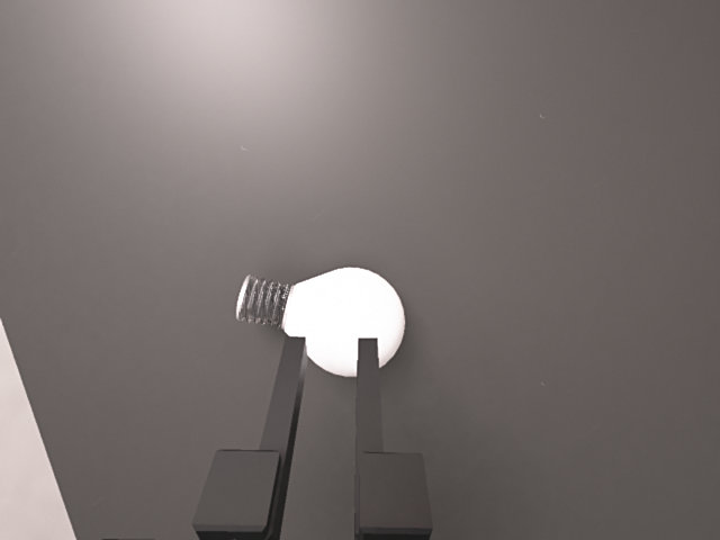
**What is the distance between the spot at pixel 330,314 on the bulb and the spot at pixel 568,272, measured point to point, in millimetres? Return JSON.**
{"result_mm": 164}

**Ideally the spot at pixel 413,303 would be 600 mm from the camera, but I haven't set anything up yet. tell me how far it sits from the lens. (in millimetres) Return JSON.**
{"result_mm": 242}

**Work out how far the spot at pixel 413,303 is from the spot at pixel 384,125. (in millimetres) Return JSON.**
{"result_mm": 110}

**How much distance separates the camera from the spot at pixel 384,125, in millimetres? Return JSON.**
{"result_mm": 217}

